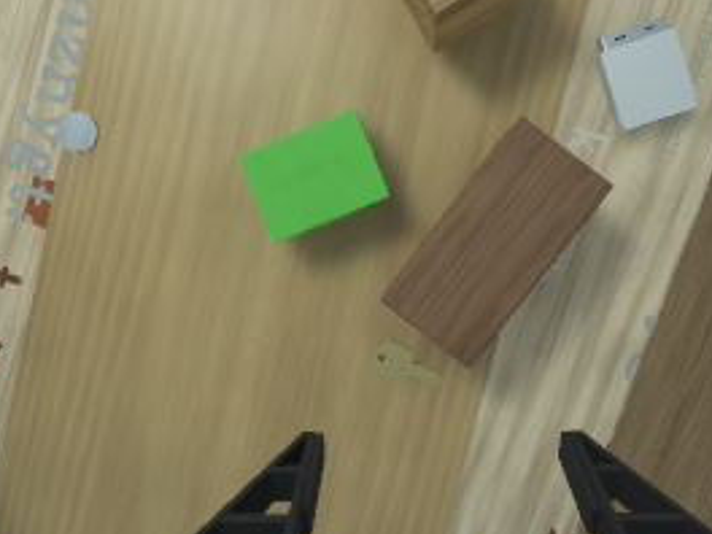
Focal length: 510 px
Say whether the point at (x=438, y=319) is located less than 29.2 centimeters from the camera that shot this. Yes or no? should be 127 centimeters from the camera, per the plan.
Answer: yes
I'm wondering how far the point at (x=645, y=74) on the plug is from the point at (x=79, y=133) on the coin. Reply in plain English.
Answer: It comes to 28.9 centimeters.
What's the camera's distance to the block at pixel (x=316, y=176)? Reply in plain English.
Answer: Estimated at 23.9 centimeters.
